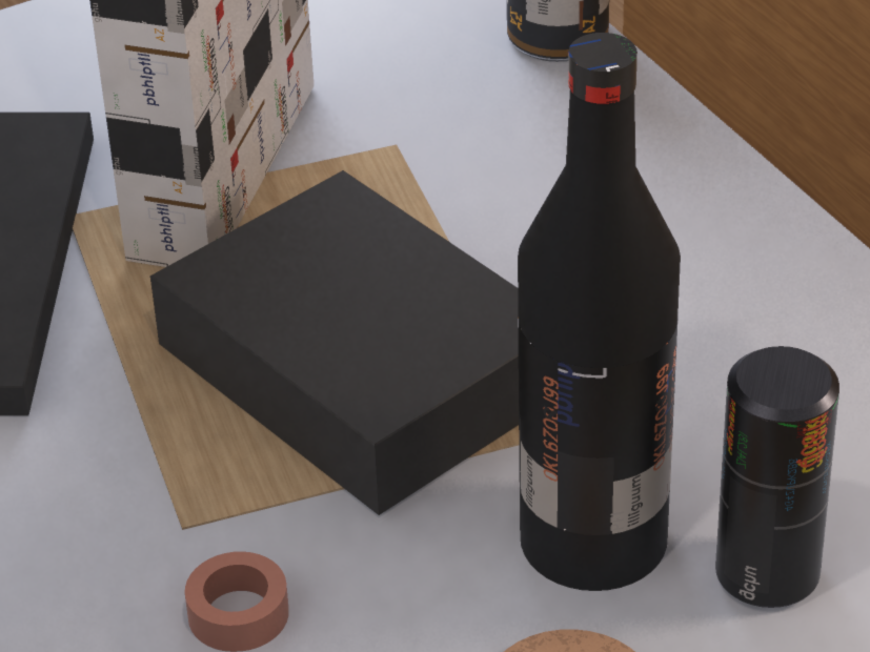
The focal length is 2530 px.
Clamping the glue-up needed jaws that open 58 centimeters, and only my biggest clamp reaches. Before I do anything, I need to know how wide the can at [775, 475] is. Around 5.1 centimeters across.
